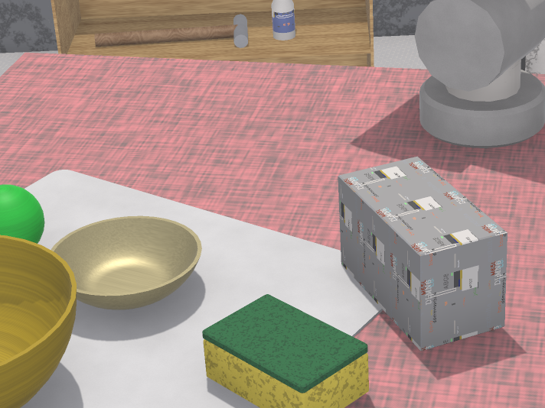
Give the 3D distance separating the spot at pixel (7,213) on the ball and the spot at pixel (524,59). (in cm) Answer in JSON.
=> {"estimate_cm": 176.8}
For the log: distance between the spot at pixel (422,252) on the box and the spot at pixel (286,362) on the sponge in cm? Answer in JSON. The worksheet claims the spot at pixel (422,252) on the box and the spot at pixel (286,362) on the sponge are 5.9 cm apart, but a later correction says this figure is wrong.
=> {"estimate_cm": 11.3}
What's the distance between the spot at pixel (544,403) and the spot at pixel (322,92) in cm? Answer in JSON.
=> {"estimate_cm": 50.7}
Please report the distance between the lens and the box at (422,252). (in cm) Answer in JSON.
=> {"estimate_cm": 85.2}
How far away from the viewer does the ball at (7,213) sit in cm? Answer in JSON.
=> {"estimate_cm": 98.8}
